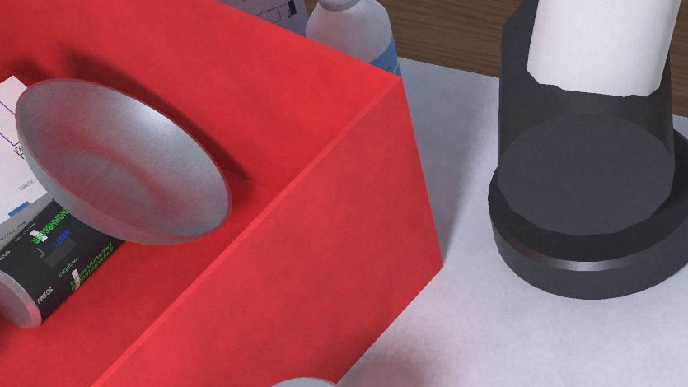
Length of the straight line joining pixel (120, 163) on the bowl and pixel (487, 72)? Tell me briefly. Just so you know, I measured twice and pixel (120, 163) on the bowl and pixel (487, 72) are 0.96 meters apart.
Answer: Straight line: 0.96 meters.
